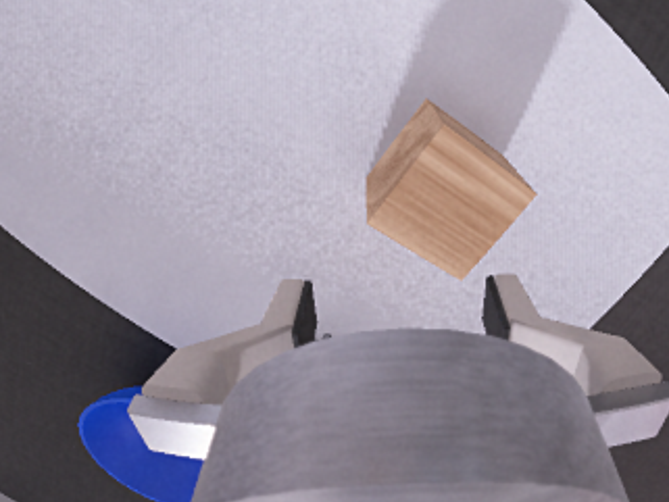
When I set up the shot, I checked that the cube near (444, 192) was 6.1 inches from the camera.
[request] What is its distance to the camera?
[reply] 6.1 inches
